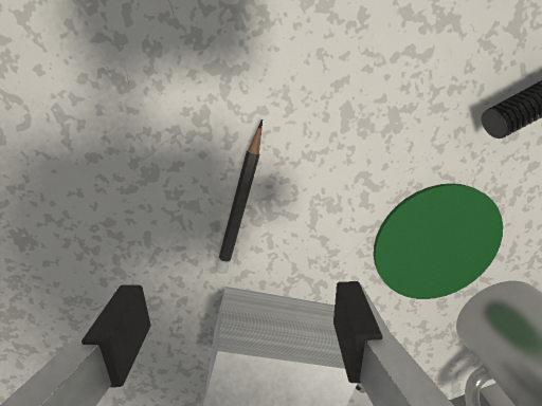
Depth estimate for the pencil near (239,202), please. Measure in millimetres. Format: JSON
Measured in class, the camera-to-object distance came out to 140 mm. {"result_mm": 140}
